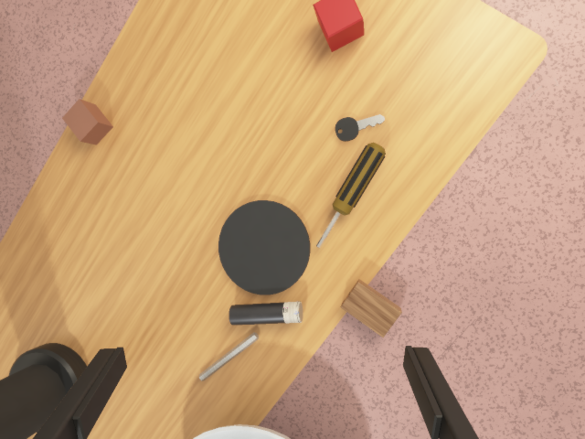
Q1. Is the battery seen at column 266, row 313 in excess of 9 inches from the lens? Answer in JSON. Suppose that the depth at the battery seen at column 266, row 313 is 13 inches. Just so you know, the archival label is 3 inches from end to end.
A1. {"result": true}

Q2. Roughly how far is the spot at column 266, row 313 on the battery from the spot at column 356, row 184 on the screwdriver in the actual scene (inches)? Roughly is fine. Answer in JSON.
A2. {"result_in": 5}

